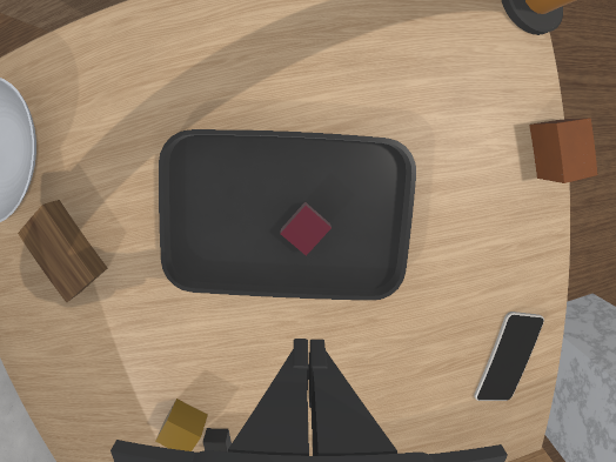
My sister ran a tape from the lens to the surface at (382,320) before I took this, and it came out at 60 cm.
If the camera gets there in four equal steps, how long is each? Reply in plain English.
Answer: That comes to 15 cm.
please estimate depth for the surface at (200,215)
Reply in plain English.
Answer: 55 cm.
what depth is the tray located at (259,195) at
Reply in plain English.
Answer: It's 54.7 cm away.
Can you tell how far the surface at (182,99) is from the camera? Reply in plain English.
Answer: That's 51.7 cm.
